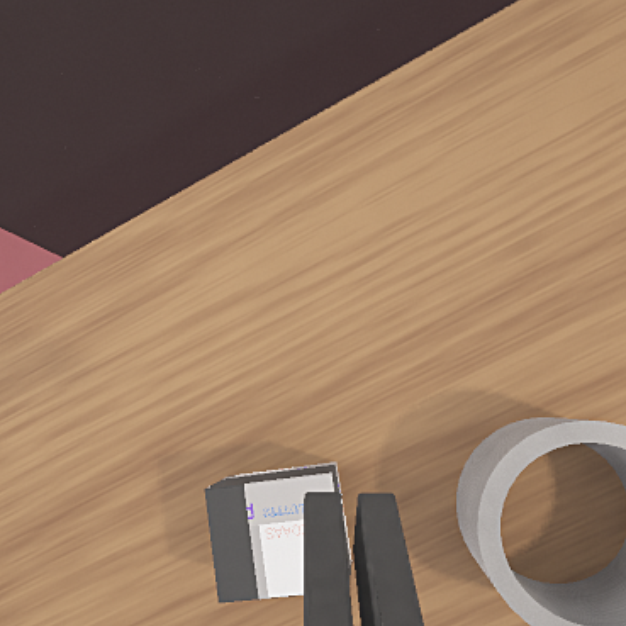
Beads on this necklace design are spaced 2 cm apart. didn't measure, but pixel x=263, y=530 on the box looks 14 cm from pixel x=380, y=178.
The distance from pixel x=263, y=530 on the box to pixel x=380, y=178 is 20.4 cm.
